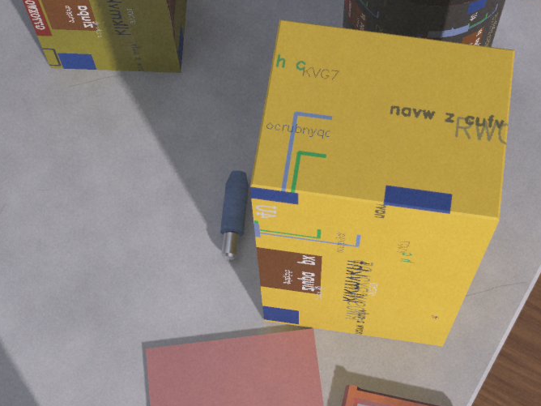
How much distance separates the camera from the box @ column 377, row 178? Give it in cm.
43.2
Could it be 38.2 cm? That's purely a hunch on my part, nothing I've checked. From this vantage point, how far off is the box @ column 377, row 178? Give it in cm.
43.2
